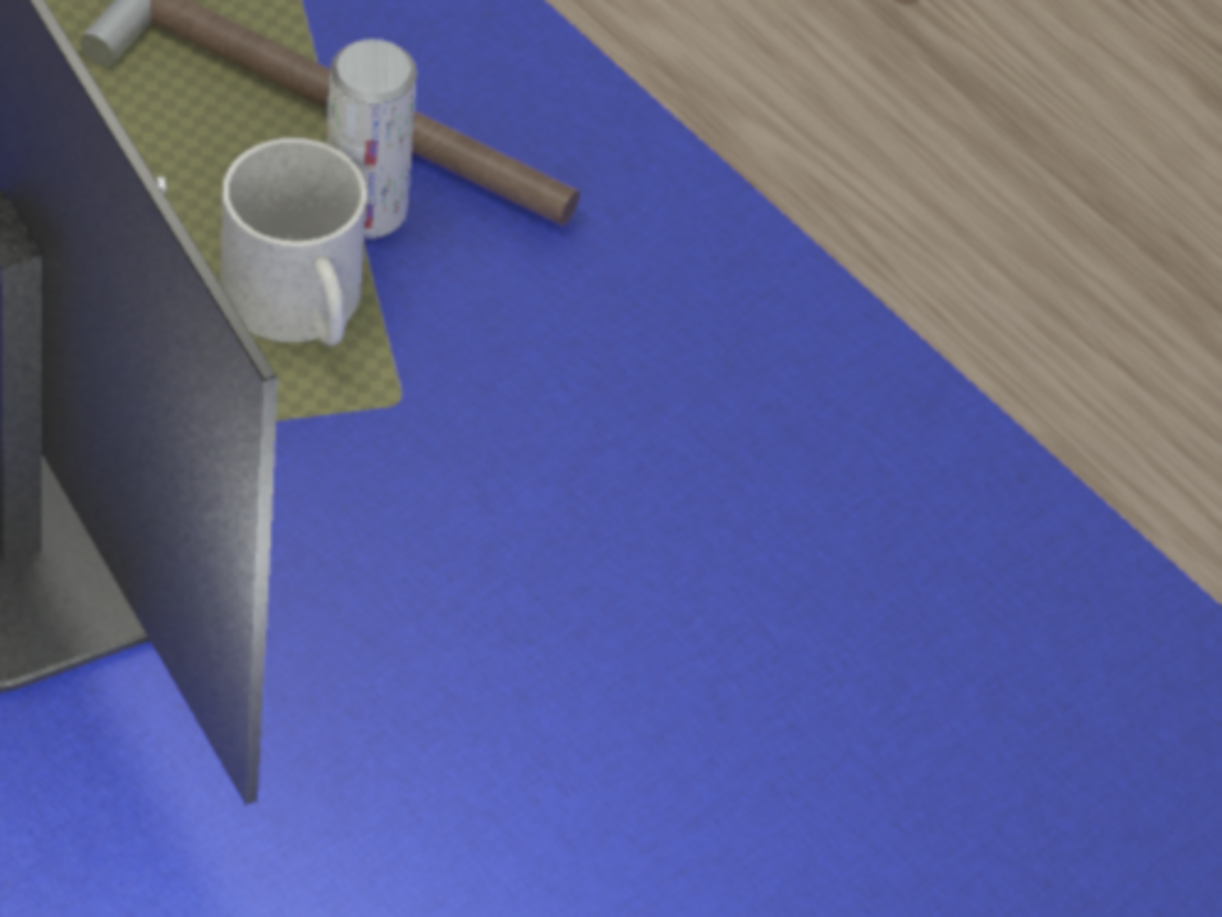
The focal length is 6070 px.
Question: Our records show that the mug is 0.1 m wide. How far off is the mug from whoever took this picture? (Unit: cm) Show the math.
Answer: Actual span = 10.0 cm (as stated)
Edge pixels: (223, 235), (363, 244)
Apparent span = sqrt((363 - 223)^2 + (244 - 235)^2) = 140 px
Distance = focal length * actual span / apparent span = 6070 * 10.0 / 140 = 433.6 cm
